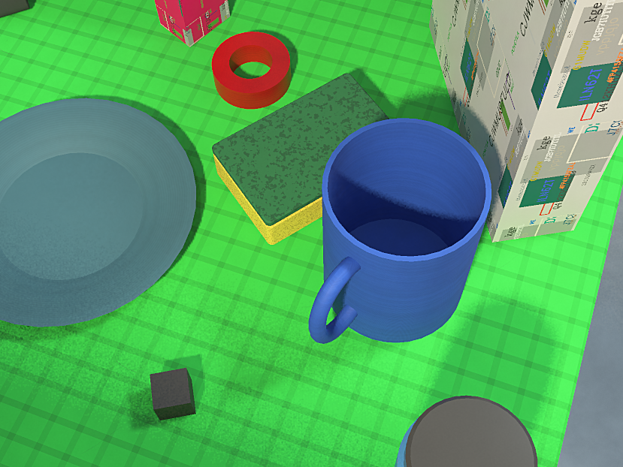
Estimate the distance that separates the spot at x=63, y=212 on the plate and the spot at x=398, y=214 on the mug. roughly 23 cm
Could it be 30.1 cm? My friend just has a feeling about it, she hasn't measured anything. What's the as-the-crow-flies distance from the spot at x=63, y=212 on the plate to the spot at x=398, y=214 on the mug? roughly 23 cm
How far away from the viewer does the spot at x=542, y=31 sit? roughly 42.2 cm
